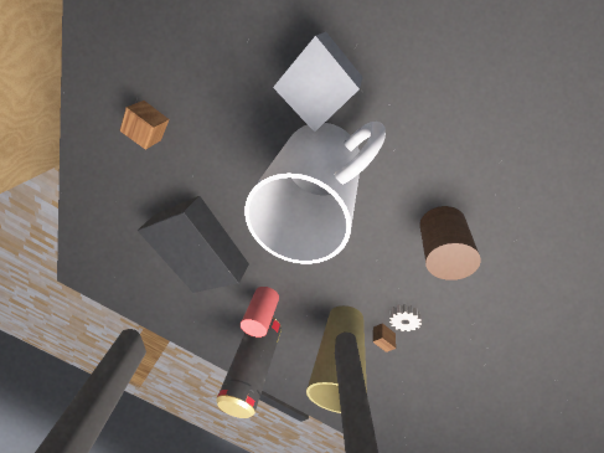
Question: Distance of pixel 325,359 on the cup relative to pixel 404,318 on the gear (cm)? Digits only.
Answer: 11.7

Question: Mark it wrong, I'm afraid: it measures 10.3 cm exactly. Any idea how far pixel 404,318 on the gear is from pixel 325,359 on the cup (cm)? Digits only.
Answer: 10.3

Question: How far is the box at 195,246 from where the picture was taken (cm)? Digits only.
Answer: 30.6

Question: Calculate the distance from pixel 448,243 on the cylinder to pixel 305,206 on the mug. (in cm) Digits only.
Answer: 11.5

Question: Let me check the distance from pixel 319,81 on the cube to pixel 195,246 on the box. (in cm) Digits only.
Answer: 20.7

